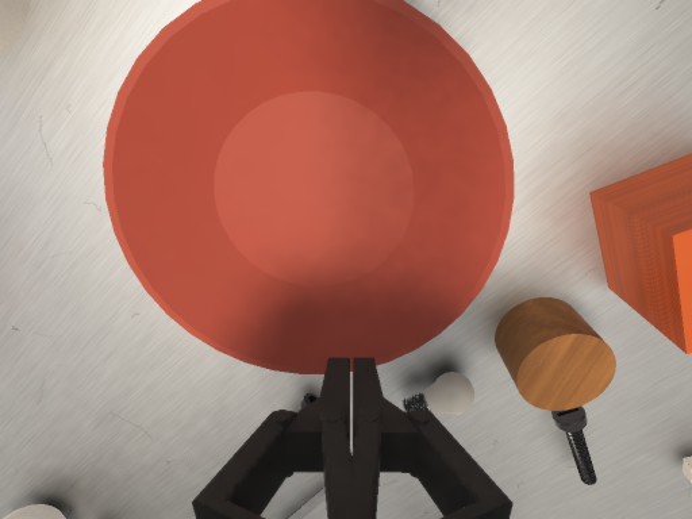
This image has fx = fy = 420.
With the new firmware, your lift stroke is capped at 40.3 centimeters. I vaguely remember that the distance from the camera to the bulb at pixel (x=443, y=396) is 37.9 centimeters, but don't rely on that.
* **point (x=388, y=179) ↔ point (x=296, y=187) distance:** 3.6 centimeters
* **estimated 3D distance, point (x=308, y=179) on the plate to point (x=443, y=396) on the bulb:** 11.5 centimeters
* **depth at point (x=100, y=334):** 19.8 centimeters
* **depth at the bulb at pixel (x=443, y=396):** 19.1 centimeters
